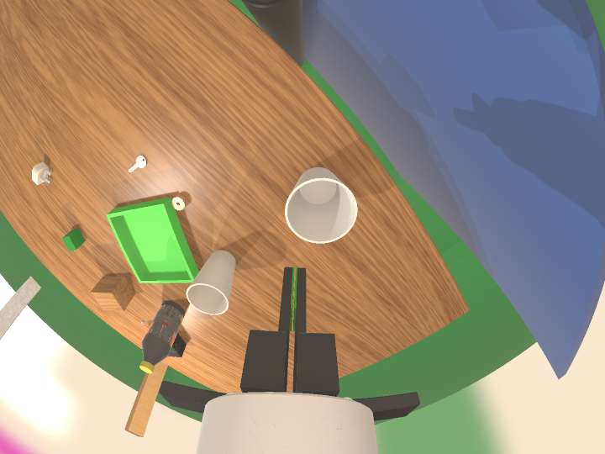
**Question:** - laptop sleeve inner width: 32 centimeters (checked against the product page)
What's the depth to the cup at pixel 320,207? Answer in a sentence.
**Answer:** It's about 39.3 centimeters away.

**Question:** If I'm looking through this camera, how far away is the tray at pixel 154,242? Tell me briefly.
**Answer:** Looks like 44.1 centimeters.

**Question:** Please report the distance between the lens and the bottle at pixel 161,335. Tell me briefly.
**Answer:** Approximately 44.4 centimeters.

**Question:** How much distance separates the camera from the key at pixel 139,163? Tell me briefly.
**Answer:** Depth: 36.3 centimeters.

